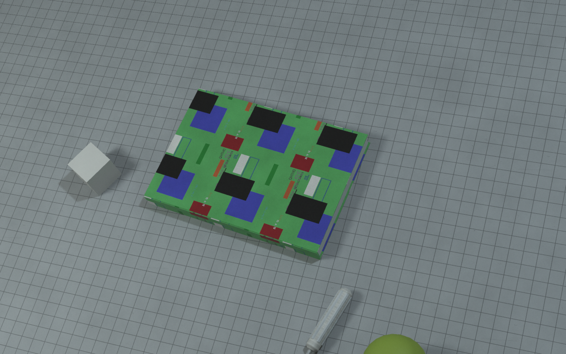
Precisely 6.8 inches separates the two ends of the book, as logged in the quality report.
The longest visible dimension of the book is 6.8 inches.
